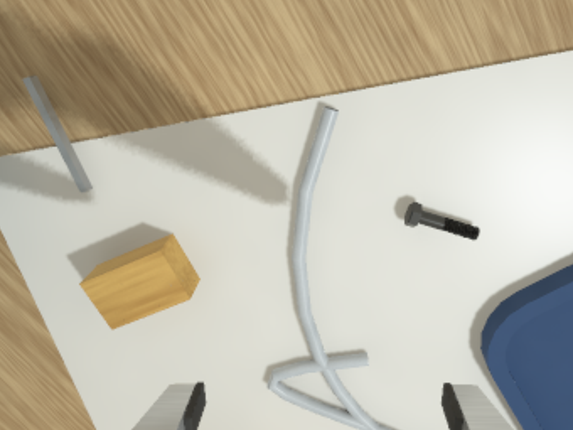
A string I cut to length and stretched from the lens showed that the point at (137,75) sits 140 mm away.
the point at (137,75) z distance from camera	140 mm
